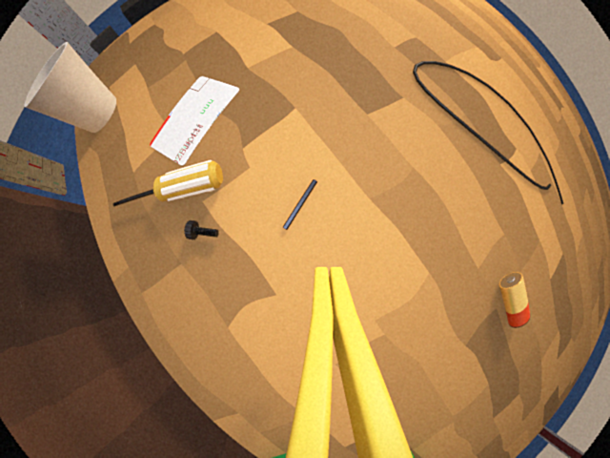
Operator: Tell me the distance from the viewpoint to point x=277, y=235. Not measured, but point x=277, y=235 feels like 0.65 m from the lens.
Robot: 0.158 m
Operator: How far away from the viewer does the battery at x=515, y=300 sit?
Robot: 0.129 m
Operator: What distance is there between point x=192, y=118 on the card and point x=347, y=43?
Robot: 0.173 m
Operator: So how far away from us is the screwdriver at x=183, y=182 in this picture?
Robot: 0.141 m
